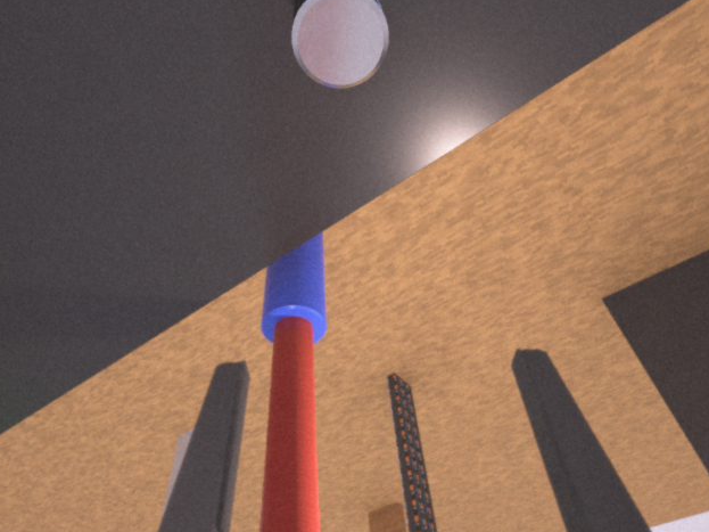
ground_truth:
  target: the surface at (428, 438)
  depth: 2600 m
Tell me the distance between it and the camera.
Roughly 2563 millimetres. The 2600 m figure must have the wrong number or unit.
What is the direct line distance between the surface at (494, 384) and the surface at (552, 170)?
approx. 1140 millimetres
